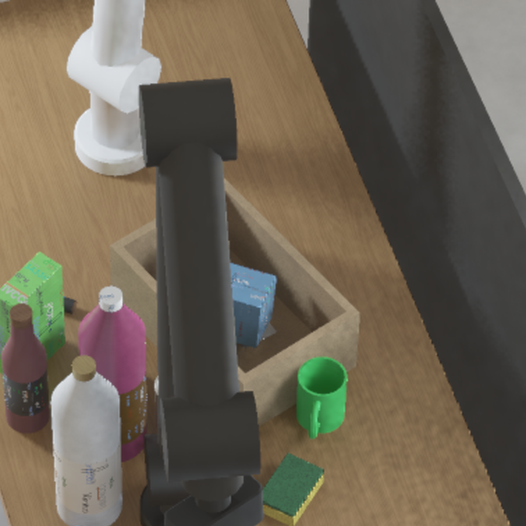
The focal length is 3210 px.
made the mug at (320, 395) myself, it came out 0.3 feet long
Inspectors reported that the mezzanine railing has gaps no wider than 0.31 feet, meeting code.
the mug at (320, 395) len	0.3 feet.
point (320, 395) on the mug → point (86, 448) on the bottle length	1 foot.
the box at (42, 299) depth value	12.4 feet.
